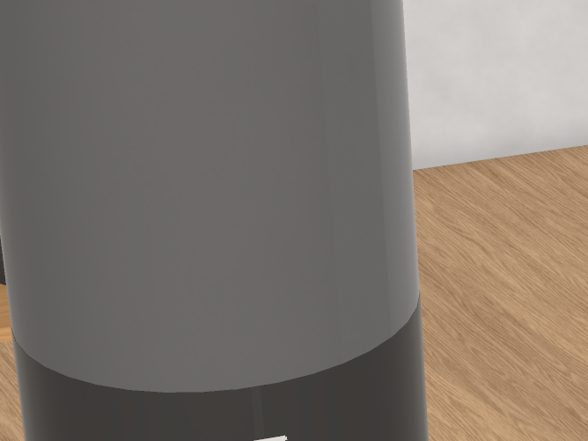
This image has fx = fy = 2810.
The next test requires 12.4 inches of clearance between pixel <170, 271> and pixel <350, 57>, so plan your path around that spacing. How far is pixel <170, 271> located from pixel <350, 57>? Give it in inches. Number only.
2.2
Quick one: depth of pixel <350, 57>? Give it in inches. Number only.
21.8
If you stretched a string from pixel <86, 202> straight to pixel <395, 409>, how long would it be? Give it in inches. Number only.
3.3
